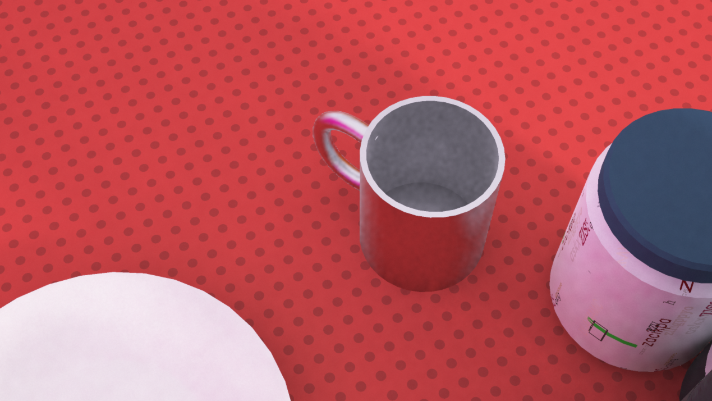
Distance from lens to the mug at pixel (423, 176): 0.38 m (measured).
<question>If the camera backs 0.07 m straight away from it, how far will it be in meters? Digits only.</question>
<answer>0.45</answer>
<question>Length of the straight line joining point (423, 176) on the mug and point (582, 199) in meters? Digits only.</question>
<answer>0.086</answer>
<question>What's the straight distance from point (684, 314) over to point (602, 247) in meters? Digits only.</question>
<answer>0.034</answer>
